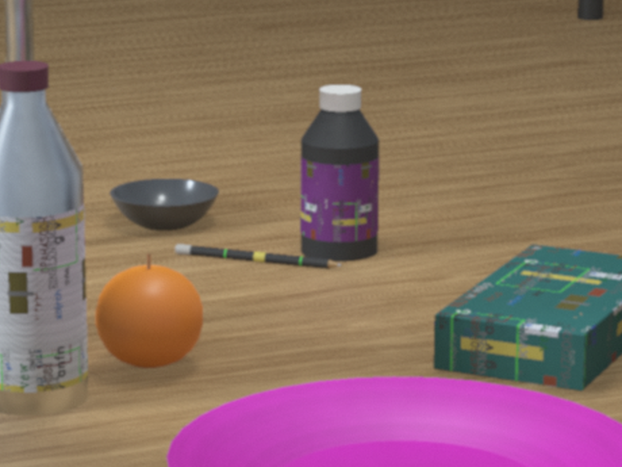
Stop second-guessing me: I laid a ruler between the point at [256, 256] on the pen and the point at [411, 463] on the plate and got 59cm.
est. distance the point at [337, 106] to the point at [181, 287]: 39cm
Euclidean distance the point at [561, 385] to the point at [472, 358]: 8cm
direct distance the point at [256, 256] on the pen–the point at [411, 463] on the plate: 59cm
